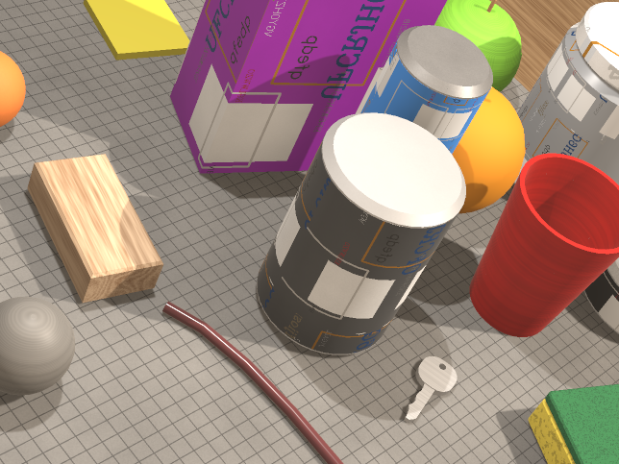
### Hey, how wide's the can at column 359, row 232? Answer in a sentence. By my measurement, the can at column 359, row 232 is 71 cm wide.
About 71 mm, going by the photo. Is 71 cm a typo?

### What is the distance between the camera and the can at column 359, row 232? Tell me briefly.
Roughly 567 mm from the viewpoint.

